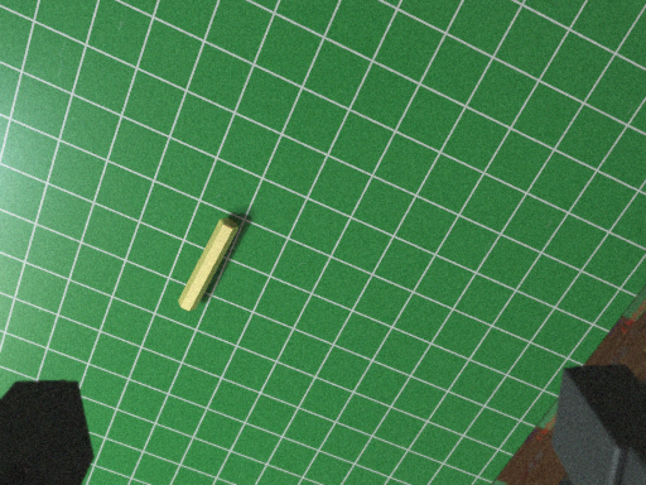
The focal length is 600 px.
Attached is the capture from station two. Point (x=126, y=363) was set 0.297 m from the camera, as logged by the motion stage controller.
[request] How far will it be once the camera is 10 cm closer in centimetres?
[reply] 19.7 cm.
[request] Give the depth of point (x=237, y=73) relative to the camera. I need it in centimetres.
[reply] Approximately 23.9 cm.
